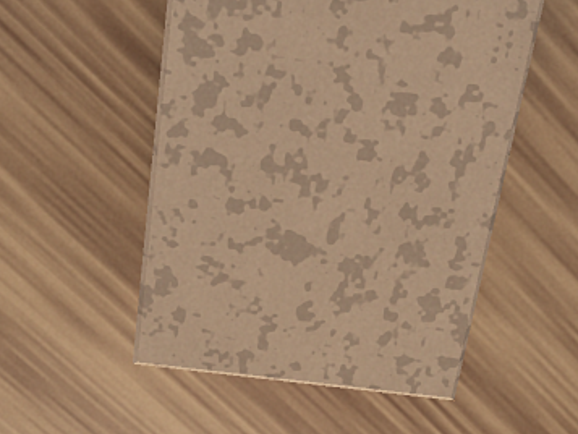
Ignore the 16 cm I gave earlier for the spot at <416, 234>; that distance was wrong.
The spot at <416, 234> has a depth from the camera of 14 cm.
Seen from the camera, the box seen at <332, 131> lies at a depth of 14 cm.
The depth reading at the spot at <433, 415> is 20 cm.
